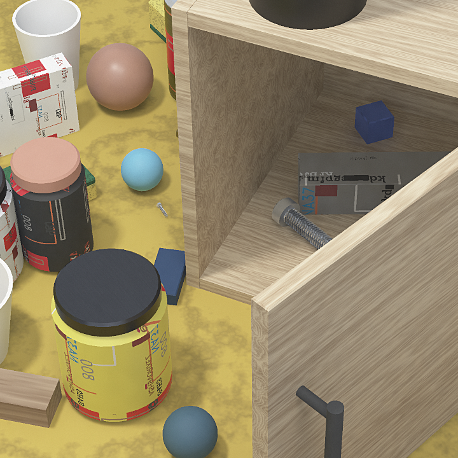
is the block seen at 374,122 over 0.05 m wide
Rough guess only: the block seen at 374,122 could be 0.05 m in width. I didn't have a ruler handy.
no

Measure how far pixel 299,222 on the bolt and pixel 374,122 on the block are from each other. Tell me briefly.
Roughly 0.15 m in a straight line.

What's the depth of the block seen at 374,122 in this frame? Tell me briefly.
Depth: 1.3 m.

